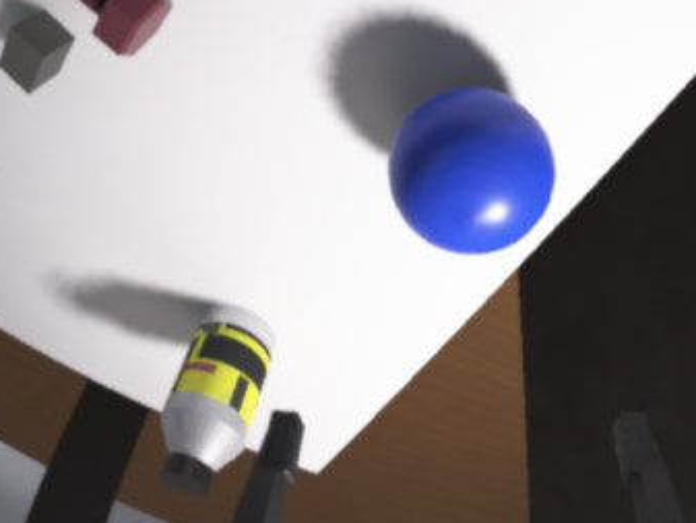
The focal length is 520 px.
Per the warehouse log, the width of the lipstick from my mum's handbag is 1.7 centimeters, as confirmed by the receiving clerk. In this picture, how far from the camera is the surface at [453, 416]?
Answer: 195 centimeters
